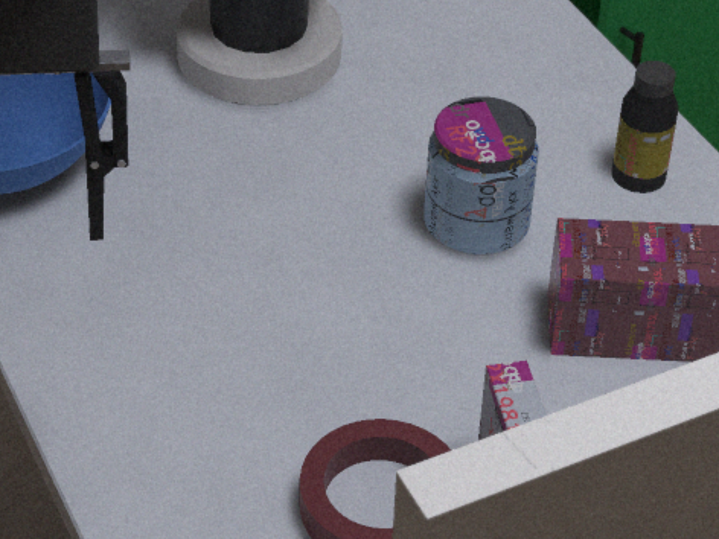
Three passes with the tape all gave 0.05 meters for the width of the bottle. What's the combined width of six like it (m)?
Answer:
0.3
